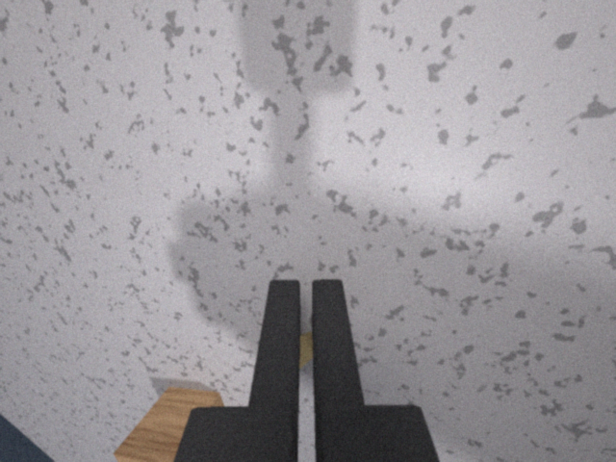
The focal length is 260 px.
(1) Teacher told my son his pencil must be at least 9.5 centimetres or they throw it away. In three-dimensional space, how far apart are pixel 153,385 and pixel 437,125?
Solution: Looks like 21 centimetres.
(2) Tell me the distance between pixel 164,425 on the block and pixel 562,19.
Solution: They're about 22.2 centimetres apart.
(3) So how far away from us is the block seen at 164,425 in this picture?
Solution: 13.5 centimetres or so.
